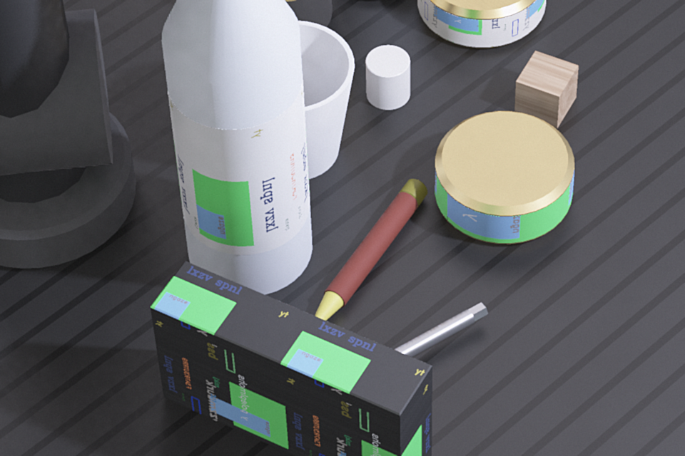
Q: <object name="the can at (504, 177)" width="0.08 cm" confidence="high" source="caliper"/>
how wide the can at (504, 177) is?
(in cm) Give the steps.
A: 0.08 cm can't be right, so I'll go by the picture.
Depth ≈ 138.6 cm
Edges: (435, 177), (573, 177)
Apparent size = 573 − 435 = 138 px
Focal length ≈ 2280 px
Actual size = depth × apparent size / focal length = 138.6 × 138 / 2280 = 8.4 cm
